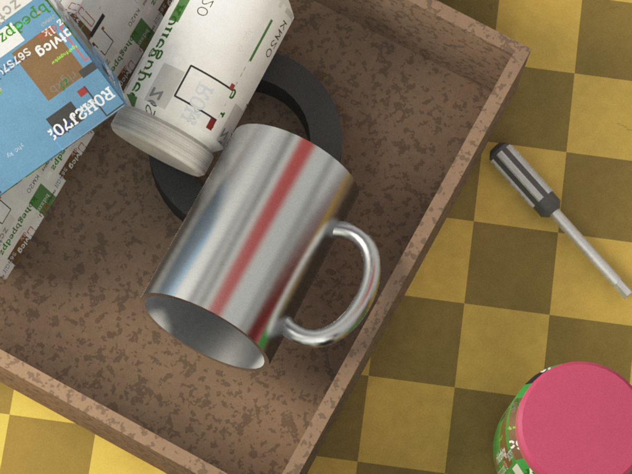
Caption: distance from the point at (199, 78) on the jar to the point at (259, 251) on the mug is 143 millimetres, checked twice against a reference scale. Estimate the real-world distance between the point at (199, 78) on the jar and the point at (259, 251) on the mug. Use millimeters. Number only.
143

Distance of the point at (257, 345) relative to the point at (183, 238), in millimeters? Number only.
92

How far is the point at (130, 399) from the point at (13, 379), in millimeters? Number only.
99

